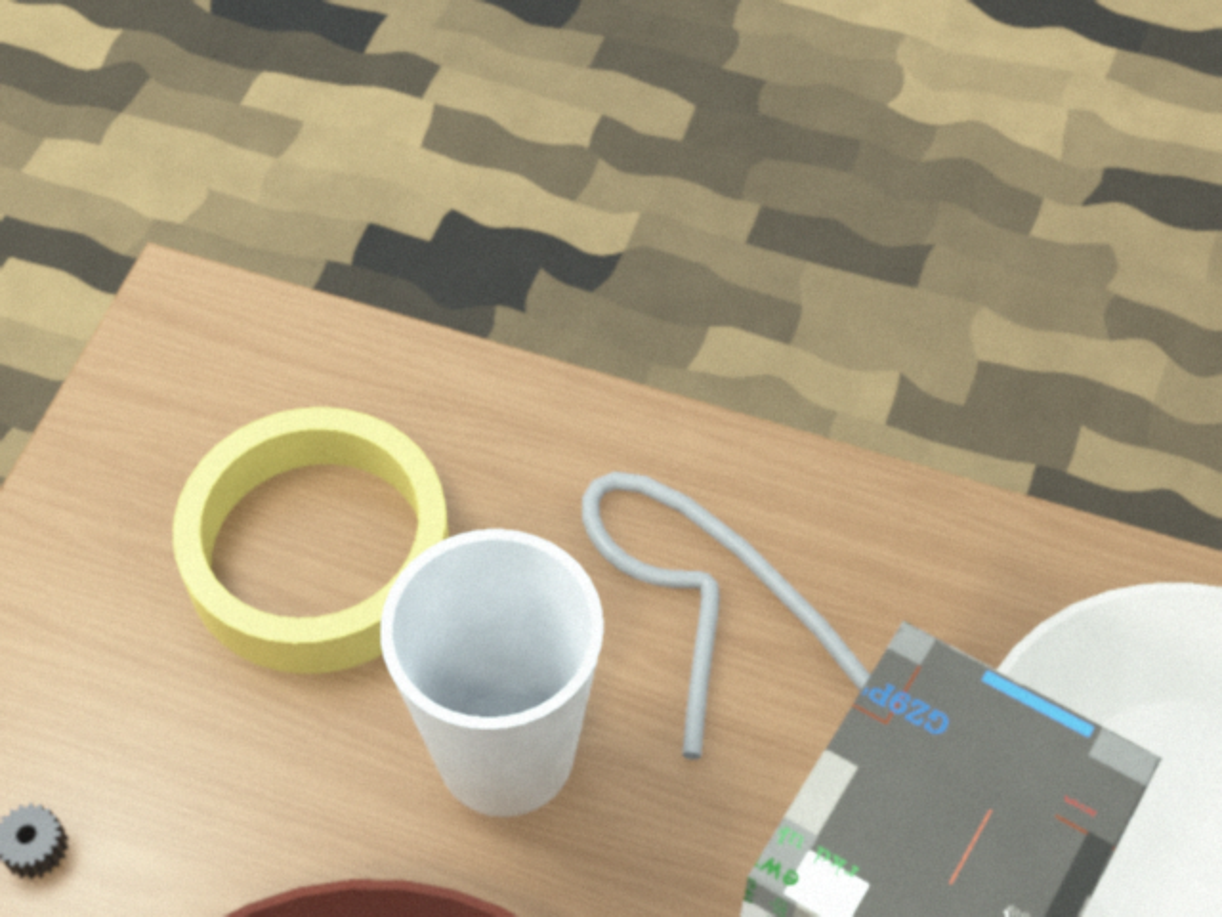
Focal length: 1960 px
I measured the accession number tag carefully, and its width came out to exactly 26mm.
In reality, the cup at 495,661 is 62mm wide.
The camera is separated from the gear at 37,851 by 627mm.
